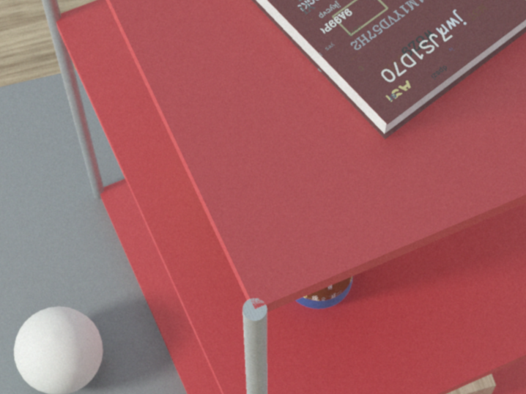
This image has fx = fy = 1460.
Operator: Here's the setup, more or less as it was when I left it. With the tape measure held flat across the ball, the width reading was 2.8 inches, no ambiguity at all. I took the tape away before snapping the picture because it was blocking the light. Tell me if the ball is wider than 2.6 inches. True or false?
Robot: true
